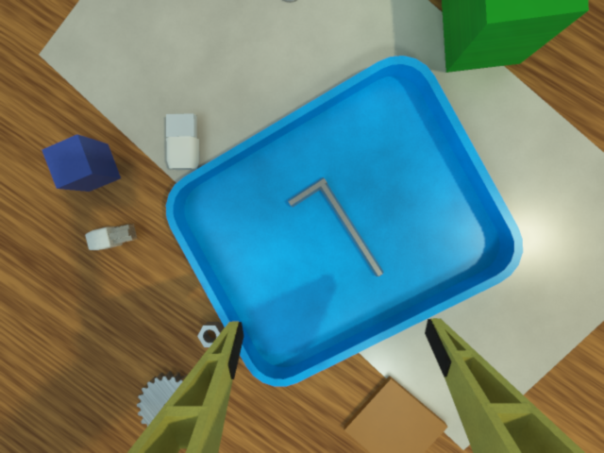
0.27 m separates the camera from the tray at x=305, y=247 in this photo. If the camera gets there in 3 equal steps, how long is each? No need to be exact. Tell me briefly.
It works out to 0.09 m.

